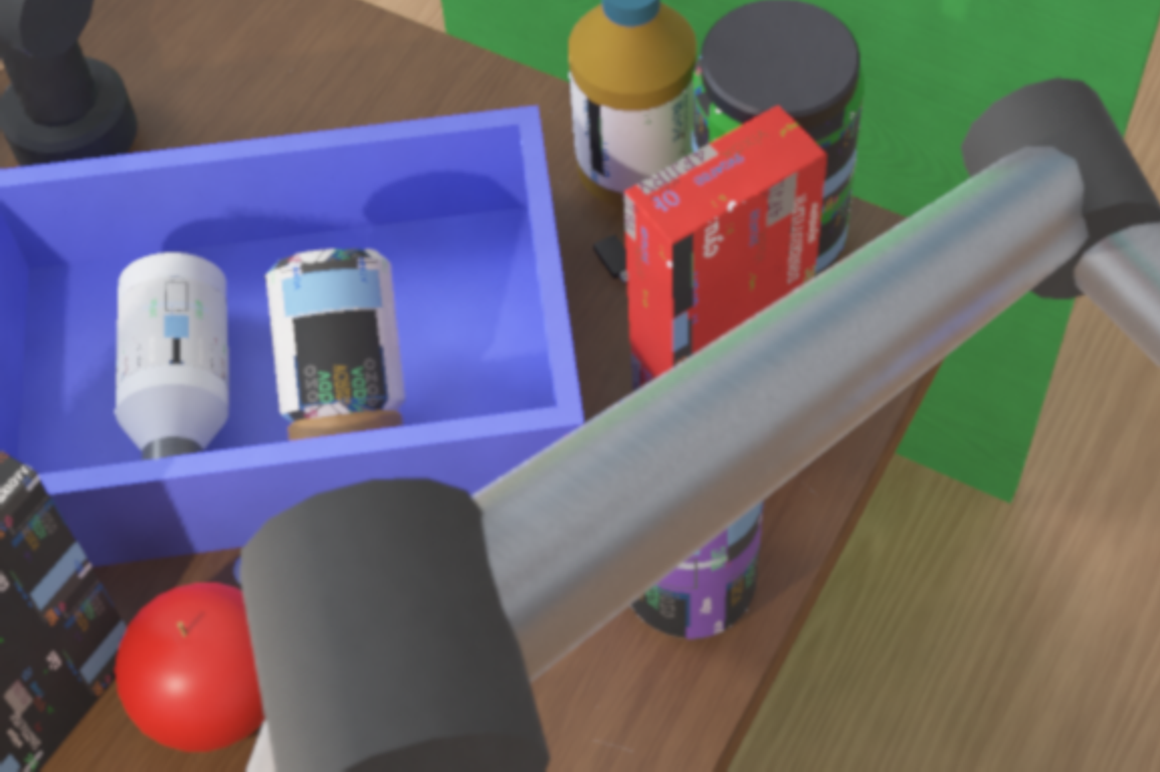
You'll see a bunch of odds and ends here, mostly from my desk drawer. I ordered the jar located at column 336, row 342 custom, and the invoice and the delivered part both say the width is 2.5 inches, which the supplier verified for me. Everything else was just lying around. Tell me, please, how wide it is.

2.5 inches.

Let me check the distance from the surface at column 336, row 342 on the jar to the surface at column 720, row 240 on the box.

8.3 inches.

